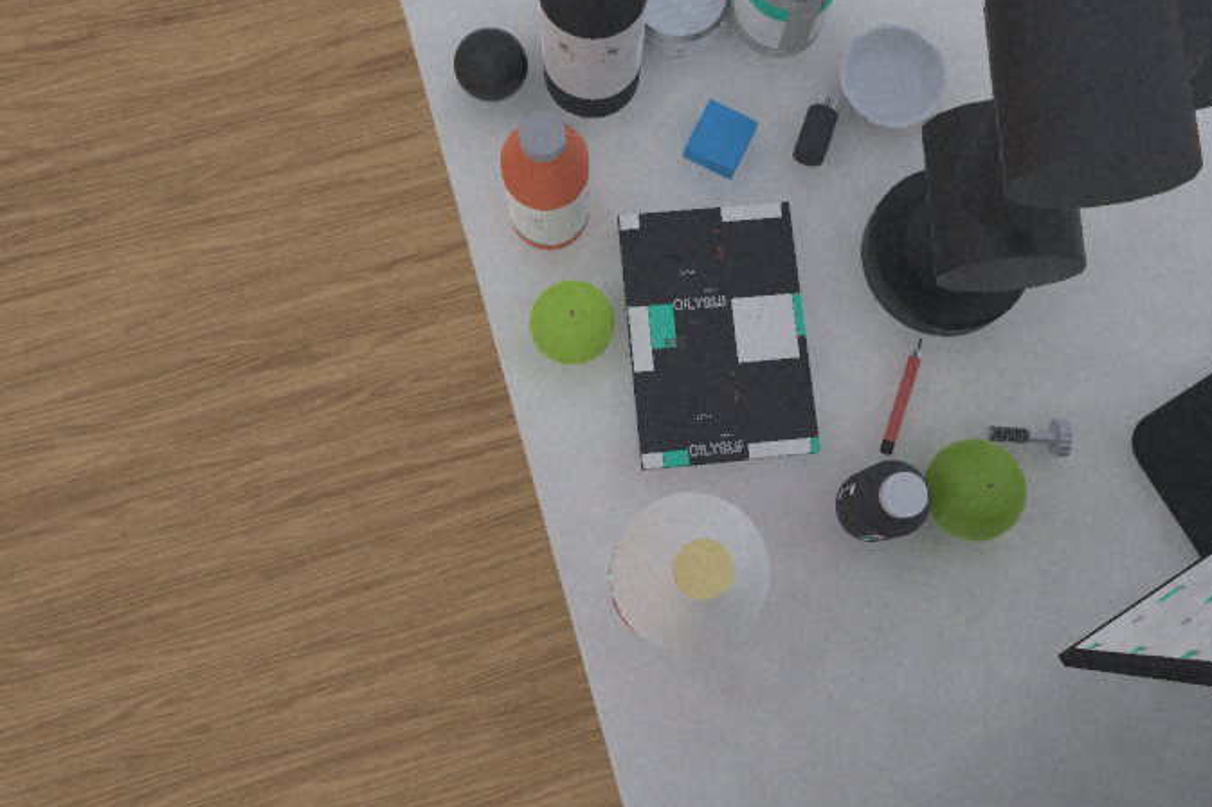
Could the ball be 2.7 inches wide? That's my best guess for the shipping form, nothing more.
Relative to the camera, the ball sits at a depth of 38.6 inches.
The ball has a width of 2.1 inches.
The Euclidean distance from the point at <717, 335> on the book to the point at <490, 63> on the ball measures 10.5 inches.
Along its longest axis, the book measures 7.5 inches.
